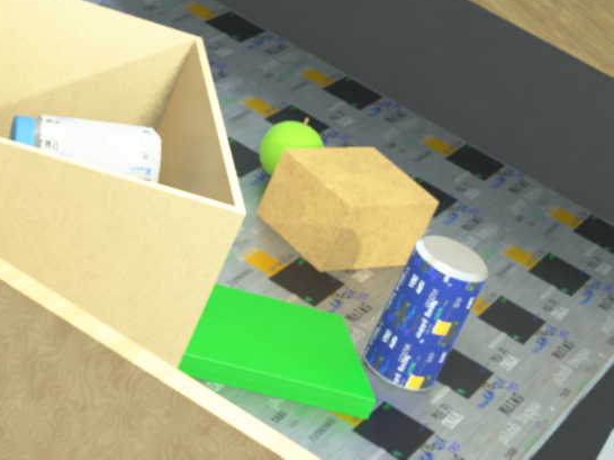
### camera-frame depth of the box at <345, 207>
Looks like 2 meters.

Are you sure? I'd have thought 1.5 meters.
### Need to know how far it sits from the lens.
Somewhere near 2 meters.

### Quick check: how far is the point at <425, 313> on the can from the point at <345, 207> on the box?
Around 0.18 meters.

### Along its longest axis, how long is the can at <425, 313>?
It's 0.13 meters long.

